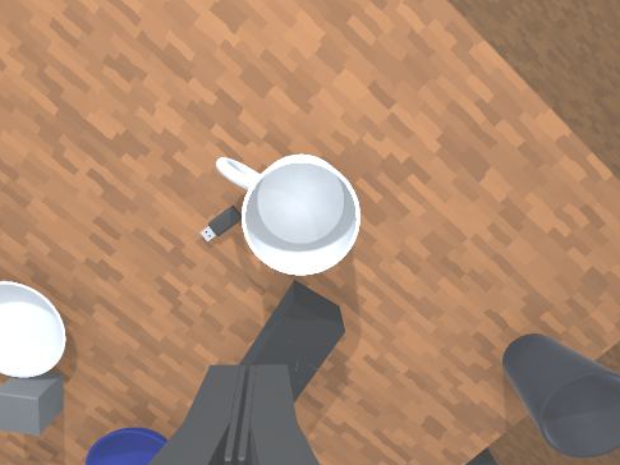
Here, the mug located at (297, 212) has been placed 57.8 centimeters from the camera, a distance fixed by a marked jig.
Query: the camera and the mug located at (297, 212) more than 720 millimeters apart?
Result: No
